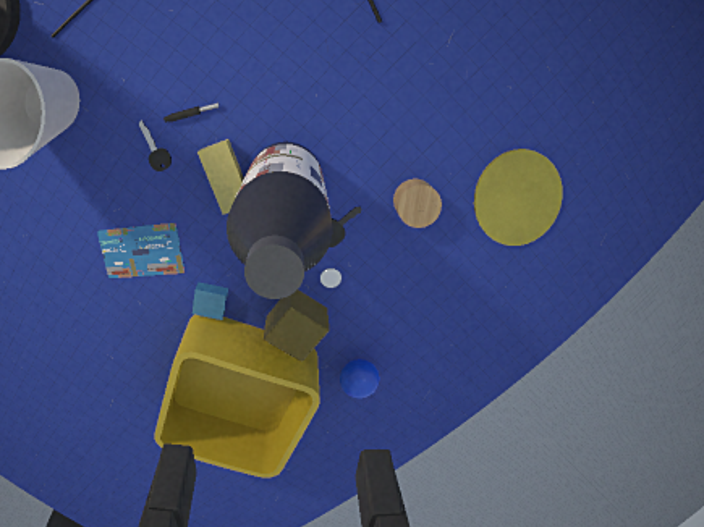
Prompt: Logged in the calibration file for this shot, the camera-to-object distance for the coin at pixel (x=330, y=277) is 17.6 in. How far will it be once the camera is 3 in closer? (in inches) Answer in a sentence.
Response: It works out to 14.6 in.

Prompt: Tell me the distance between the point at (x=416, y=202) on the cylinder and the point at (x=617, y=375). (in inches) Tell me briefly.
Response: 78 in

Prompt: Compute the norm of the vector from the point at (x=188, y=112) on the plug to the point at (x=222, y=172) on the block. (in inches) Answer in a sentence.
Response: I get 2.4 in.

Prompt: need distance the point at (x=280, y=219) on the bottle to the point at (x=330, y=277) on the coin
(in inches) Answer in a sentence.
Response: It comes to 8.2 in.

